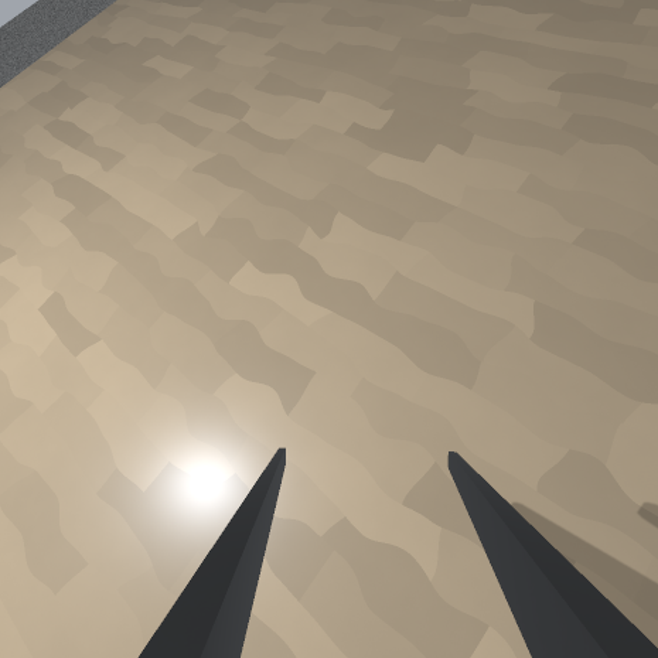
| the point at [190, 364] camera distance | 31 cm. |
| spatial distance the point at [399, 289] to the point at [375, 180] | 12 cm. |
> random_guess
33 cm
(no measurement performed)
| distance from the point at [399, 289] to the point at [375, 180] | 12 cm. |
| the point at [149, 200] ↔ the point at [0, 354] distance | 21 cm. |
